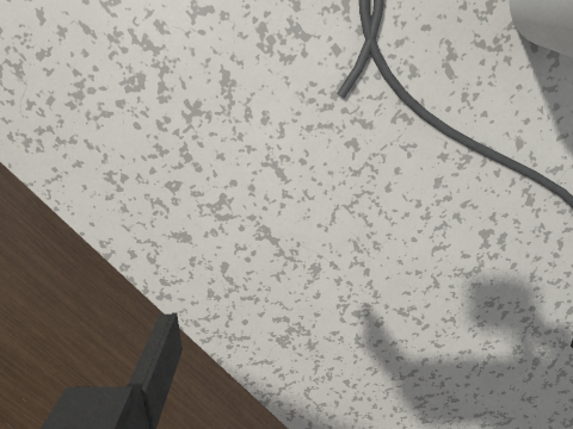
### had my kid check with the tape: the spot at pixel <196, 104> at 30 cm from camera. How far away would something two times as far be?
60 cm

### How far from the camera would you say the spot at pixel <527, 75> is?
29 cm

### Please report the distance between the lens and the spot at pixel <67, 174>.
32 cm

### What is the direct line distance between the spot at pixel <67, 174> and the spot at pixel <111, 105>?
7 cm

